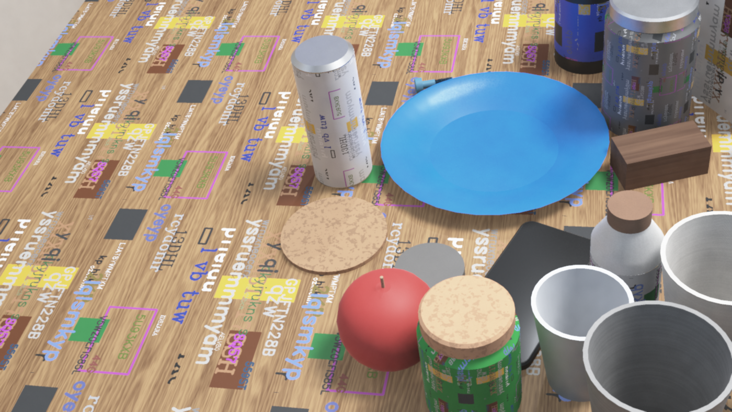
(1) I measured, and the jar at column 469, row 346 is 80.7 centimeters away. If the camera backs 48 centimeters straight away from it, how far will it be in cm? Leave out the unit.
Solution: 128.7
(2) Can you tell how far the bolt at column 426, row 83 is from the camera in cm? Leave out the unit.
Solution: 127.8
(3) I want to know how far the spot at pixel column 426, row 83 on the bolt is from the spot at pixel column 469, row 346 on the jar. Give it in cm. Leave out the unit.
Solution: 54.6
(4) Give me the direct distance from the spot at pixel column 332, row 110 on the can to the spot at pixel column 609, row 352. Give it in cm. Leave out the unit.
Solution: 42.4
